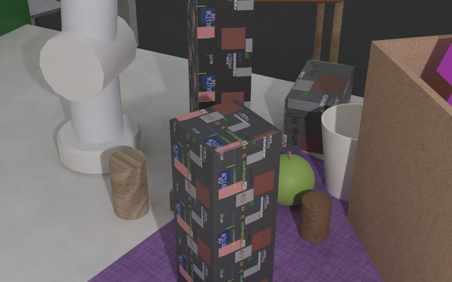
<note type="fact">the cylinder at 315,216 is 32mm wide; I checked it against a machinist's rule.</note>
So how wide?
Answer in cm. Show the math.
Physical span ≈ 3.2 cm, as given
So the width is 3.2 cm.
